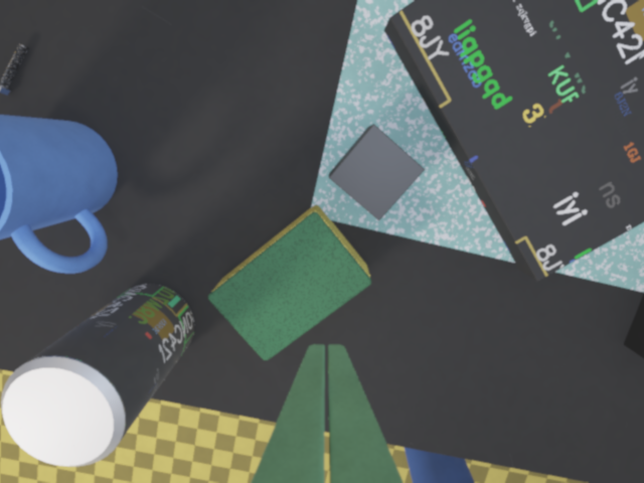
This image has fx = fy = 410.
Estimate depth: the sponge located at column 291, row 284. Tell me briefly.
I'd estimate 28.2cm.
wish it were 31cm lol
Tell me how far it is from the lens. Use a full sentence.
The camera is 28.2cm from the sponge located at column 291, row 284.
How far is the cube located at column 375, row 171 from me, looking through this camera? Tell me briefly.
25.9cm from the camera.
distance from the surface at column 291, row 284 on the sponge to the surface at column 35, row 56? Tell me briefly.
They're about 24cm apart.
